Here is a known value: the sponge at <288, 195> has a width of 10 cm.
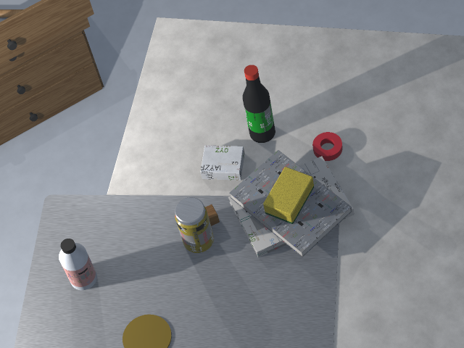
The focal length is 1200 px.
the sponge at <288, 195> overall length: 15 cm
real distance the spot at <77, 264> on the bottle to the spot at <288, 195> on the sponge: 63 cm
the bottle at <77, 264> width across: 8 cm
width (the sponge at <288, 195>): 10 cm
